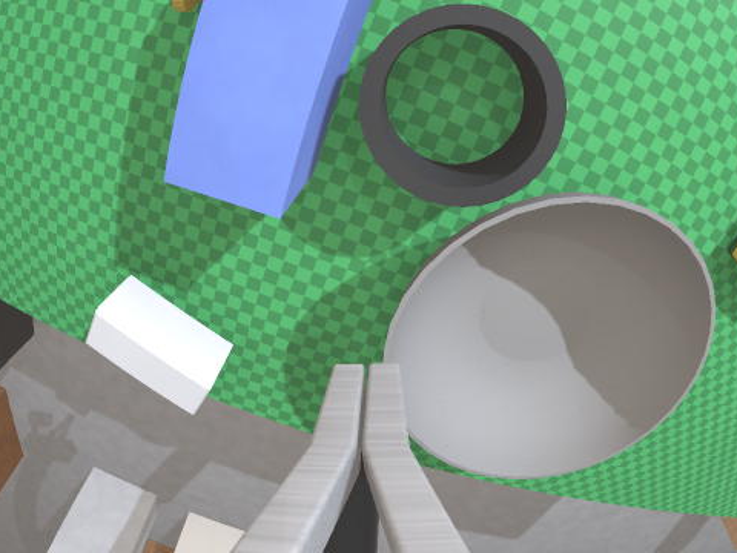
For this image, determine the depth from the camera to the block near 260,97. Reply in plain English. The depth of the block near 260,97 is 6.9 inches.
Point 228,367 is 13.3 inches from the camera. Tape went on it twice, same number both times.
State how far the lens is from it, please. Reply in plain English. Along the camera's viewing axis, point 228,367 is 13.3 inches out.
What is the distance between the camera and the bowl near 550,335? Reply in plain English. The range from the camera to the bowl near 550,335 is 11.7 inches.
